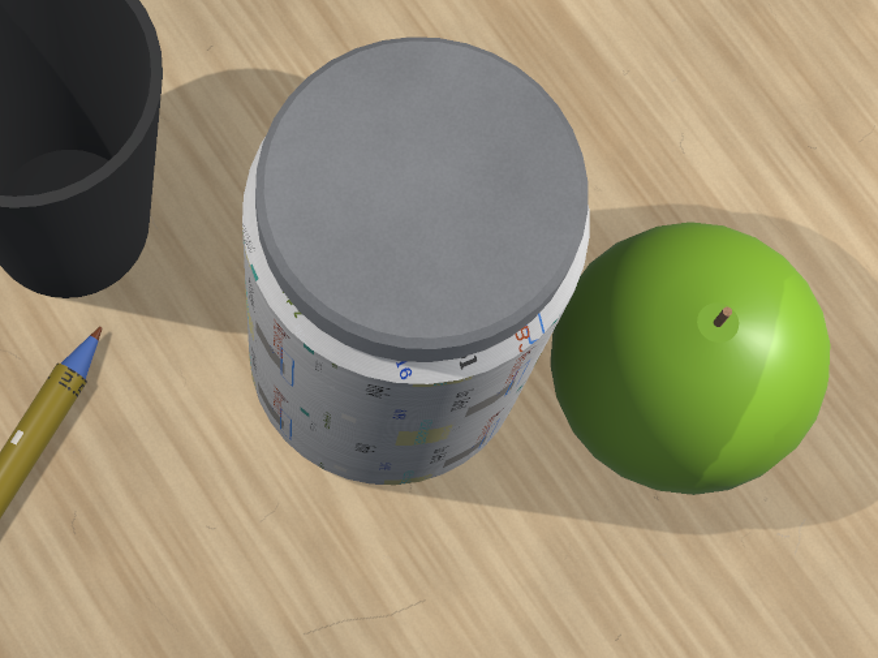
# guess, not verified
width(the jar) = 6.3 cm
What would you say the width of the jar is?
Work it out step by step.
Distance from the camera ≈ 41.1 cm
Edges: (244, 260), (584, 260)
Size in the image = 584 − 244 = 340 px
Focal length ≈ 1770 px
Real size = distance from the camera × size in the image / focal length = 41.1 × 340 / 1770 = 7.9 cm
